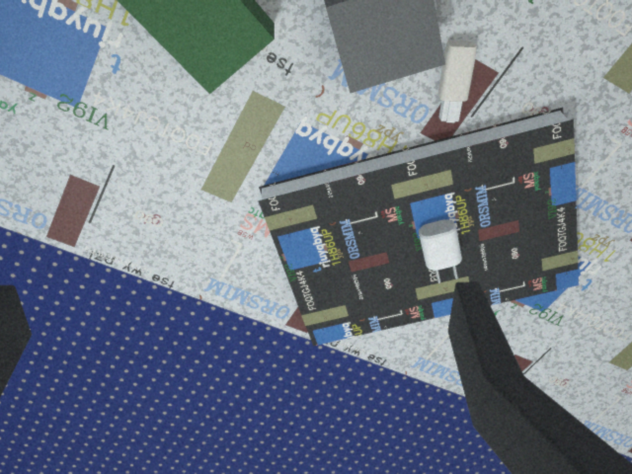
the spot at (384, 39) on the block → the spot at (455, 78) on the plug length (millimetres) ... 69
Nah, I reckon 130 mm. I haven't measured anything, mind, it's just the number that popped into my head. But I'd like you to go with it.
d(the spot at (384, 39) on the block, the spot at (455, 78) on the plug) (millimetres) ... 69
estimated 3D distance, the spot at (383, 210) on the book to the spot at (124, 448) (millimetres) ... 1347
